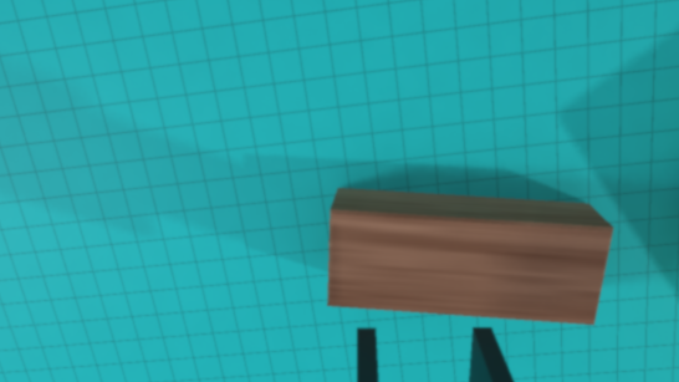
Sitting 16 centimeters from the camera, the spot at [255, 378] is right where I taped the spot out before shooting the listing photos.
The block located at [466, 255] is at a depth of 12.3 centimeters.
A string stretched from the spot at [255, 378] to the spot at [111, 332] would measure 4.3 centimeters.
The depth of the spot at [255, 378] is 16 centimeters.
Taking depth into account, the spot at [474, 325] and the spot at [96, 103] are 11.3 centimeters apart.
